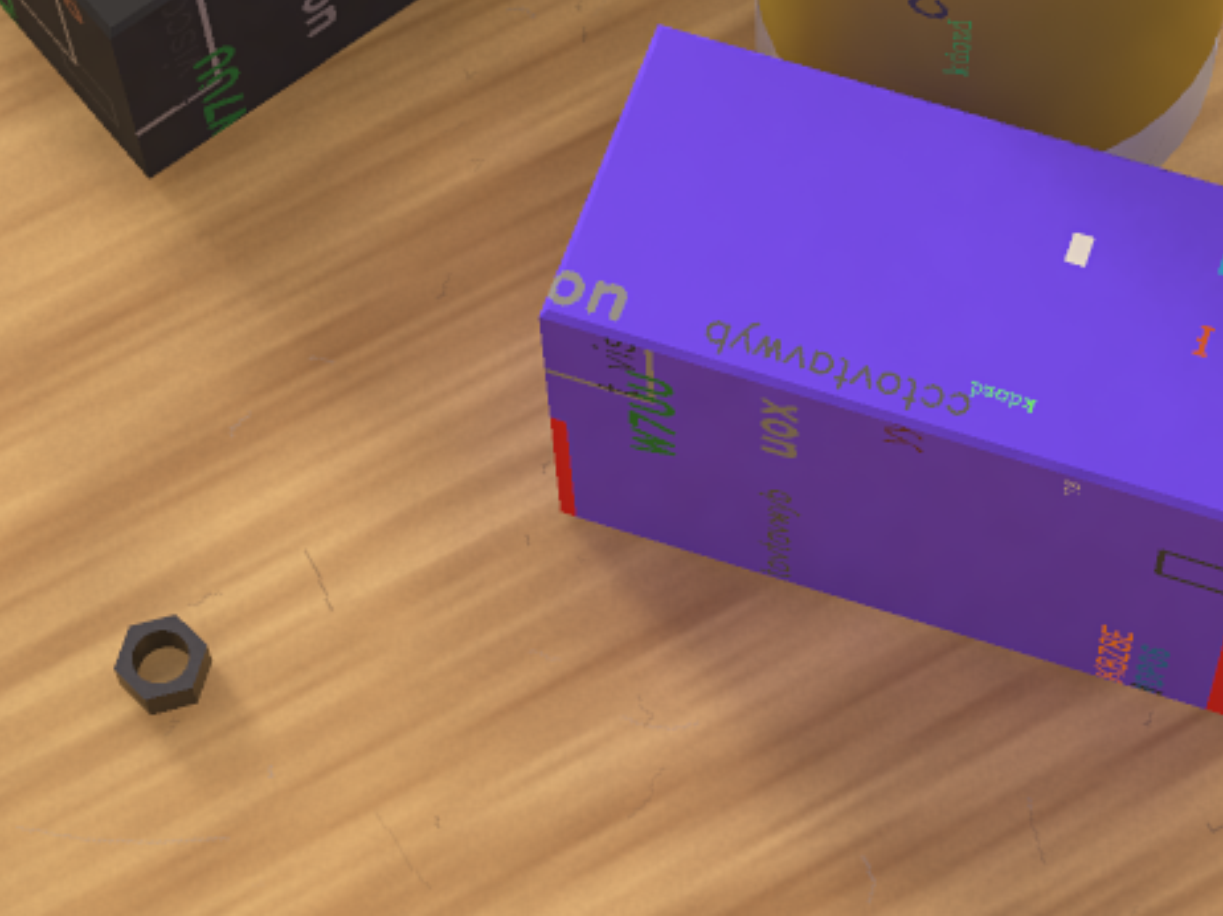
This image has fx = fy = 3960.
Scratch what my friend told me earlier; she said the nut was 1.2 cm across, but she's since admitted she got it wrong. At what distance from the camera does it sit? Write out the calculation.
Physical size ≈ 1.1 cm
Edge pixels: (116, 676), (209, 653)
Size in pixels = √((209 − 116)² + (676 − 653)²) = 96 px
Depth = focal length × physical size / size in pixels = 3960 × 1.1 / 96 = 45.4 cm
